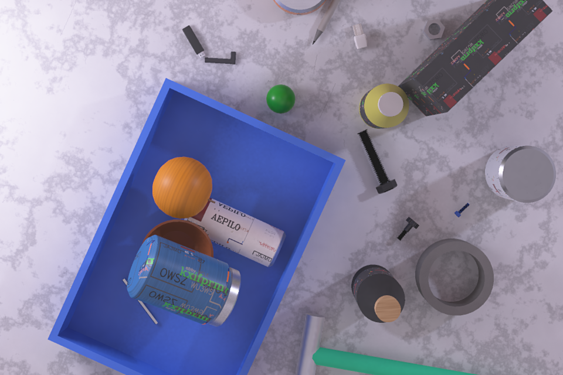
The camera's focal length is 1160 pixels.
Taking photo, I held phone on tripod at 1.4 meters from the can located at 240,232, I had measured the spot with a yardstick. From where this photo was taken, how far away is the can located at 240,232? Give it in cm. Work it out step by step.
Depth ≈ 140.0 cm (as stated)
There's nothing to calculate: the depth is 140.0 cm.
